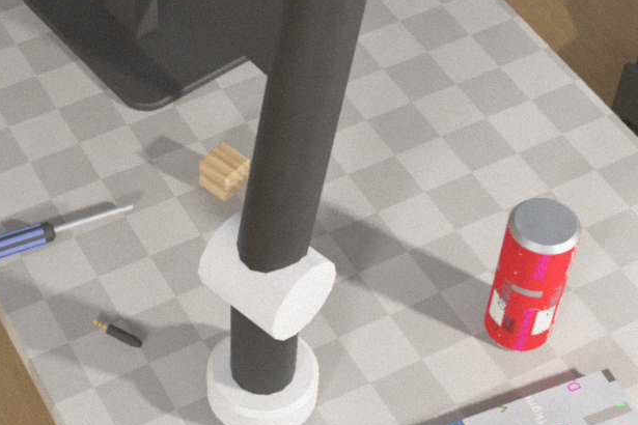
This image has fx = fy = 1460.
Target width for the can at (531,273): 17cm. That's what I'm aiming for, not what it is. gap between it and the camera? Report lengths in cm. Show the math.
True size: about 5.1 cm
Edges: (497, 266), (565, 283)
Size in the image = sqrt((565 - 497)^2 + (283 - 266)^2) = 70 px
Depth = focal length * true size / size in the image = 1460 * 5.1 / 70 = 106.4 cm
